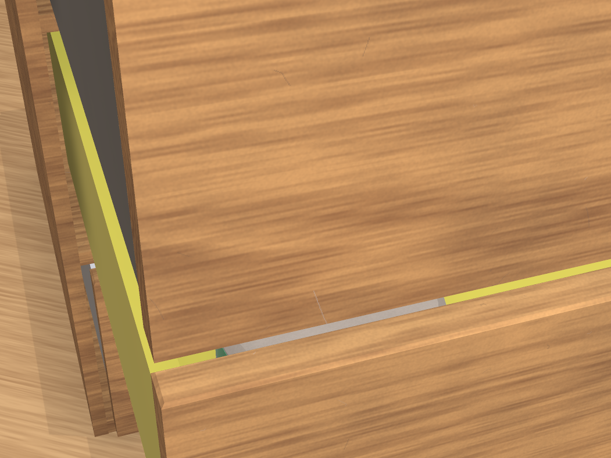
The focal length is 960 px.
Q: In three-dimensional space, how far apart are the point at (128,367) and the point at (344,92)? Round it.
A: Straight line: 7 inches.
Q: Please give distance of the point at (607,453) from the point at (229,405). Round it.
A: Around 5 inches, point to point.
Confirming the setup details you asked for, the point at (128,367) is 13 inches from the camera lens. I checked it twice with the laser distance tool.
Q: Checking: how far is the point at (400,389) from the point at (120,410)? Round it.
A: Straight line: 10 inches.
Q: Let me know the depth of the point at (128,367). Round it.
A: I'll go with the given 13 inches.
